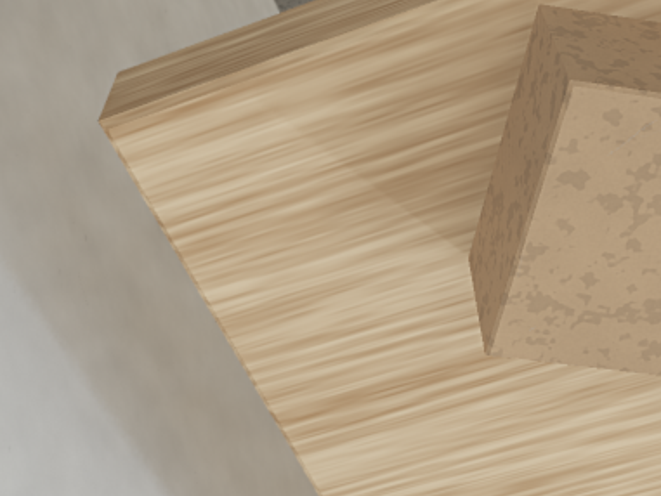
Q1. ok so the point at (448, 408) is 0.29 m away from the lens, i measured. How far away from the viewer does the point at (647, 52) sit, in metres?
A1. around 0.21 m

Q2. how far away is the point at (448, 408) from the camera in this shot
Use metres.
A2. 0.29 m

